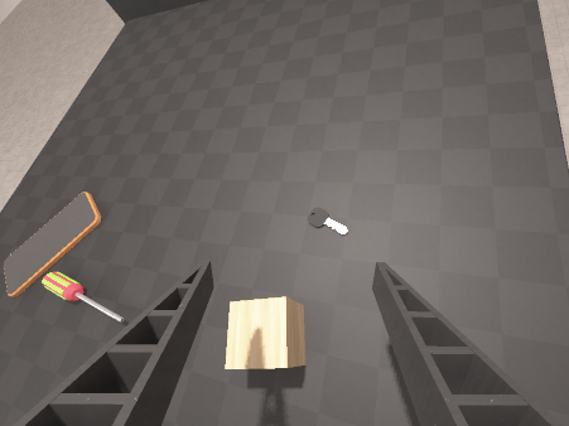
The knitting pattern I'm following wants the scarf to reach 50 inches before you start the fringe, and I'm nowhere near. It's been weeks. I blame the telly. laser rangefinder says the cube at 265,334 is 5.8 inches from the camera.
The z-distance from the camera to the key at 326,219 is 7.8 inches.
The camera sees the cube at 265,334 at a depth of 5.8 inches.
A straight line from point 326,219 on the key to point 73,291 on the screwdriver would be 8.5 inches long.
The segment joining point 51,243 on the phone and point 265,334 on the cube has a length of 10.3 inches.
